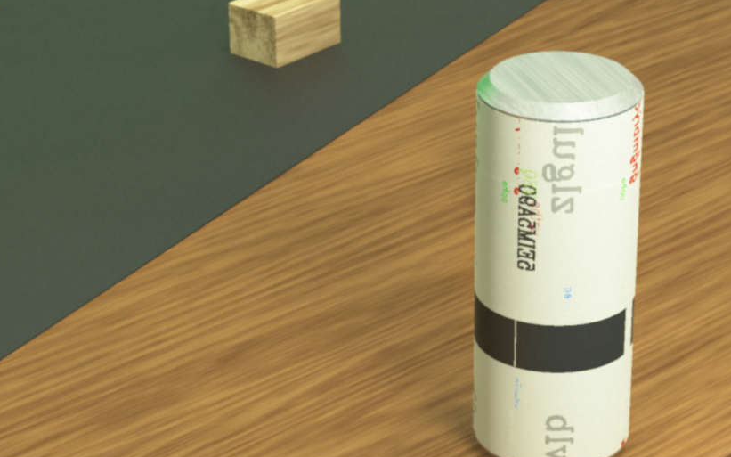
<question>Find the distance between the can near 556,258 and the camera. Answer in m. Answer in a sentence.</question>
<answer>It's about 0.716 m away.</answer>
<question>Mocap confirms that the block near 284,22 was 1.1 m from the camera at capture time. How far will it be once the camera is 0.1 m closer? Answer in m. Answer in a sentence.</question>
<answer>It works out to 1 m.</answer>
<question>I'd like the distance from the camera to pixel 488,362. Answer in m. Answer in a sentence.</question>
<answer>The depth is 0.755 m.</answer>
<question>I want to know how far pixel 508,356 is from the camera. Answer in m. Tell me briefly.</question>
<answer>Depth: 0.746 m.</answer>
